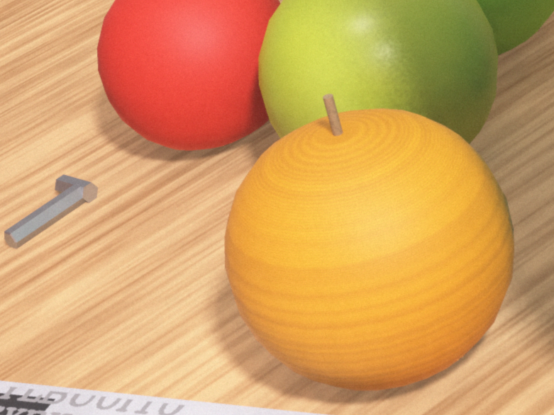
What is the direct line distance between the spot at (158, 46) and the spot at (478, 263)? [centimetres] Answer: 17 cm
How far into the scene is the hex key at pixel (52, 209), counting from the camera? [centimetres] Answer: 61.6 cm
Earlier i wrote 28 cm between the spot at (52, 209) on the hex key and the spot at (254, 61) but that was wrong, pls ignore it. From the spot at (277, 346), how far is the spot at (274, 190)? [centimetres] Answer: 3.8 cm
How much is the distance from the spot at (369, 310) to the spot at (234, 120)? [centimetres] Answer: 16.5 cm
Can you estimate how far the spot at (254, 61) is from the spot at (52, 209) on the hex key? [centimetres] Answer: 7.8 cm
